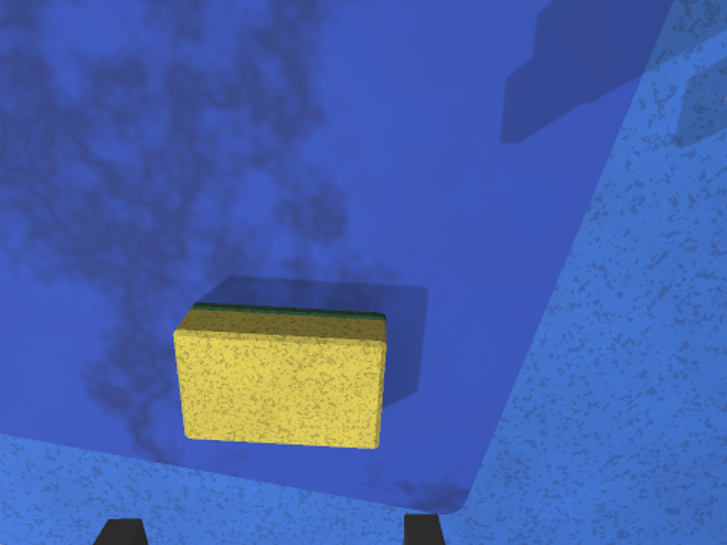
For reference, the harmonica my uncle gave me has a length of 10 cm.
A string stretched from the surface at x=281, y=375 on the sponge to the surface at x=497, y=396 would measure 11 cm.
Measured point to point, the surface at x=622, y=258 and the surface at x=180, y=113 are 19 cm apart.
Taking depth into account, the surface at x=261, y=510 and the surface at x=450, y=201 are 20 cm apart.
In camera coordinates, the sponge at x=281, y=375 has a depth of 23 cm.
